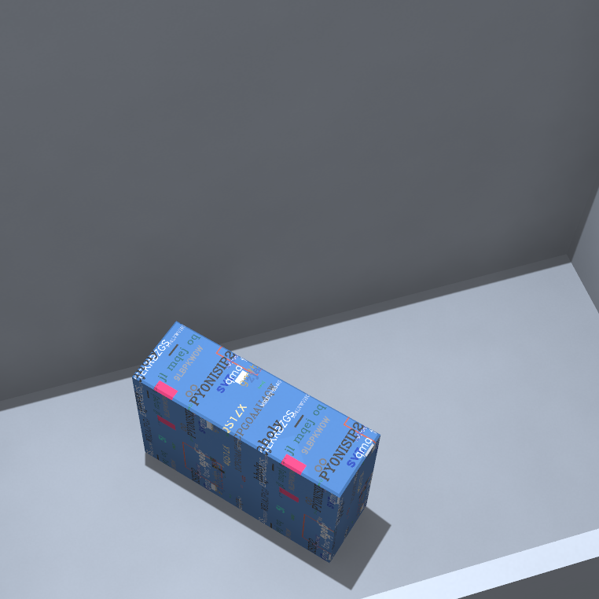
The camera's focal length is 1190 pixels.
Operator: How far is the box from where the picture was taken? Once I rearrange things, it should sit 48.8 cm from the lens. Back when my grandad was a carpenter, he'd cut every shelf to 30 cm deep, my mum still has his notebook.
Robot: 42.1 cm
